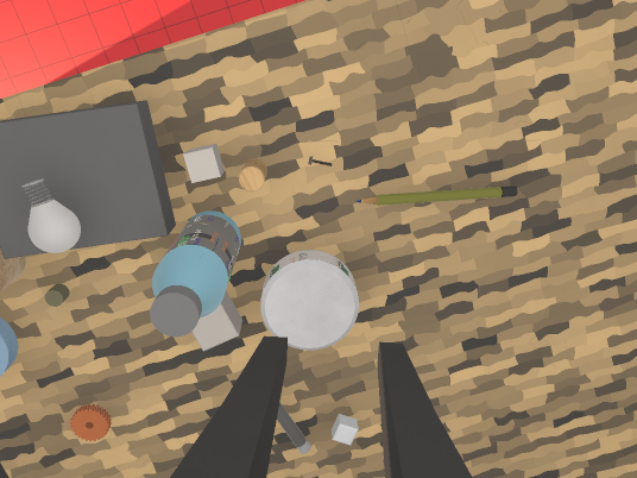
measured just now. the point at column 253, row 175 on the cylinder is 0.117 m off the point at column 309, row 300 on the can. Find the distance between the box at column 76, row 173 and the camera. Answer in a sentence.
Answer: The camera is 0.478 m from the box at column 76, row 173.
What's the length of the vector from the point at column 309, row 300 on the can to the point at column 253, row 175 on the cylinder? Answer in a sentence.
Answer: It comes to 0.117 m.
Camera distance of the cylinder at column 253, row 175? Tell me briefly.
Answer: 0.477 m.
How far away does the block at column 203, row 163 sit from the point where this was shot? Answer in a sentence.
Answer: The camera is 0.488 m from the block at column 203, row 163.
